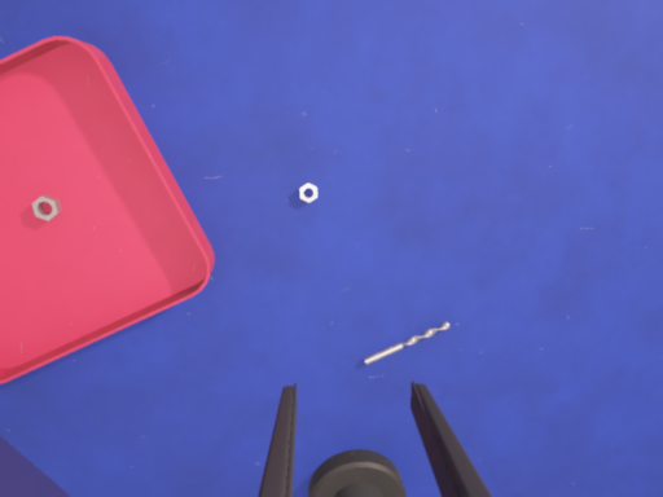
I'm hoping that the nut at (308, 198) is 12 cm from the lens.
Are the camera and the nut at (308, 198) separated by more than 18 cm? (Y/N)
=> Y.
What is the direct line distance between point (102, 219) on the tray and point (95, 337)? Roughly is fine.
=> Approximately 9 cm.
